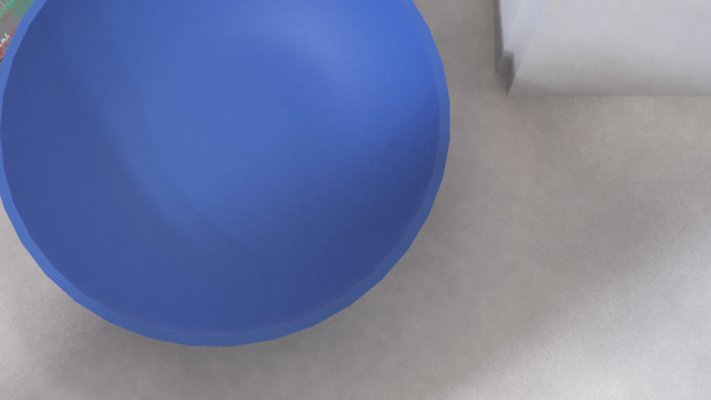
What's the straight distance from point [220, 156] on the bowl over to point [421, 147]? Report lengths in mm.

66mm

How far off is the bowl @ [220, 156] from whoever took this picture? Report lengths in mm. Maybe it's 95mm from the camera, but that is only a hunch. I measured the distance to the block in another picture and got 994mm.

366mm

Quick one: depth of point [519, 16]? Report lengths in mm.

329mm

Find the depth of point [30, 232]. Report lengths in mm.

325mm

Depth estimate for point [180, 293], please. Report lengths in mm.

346mm

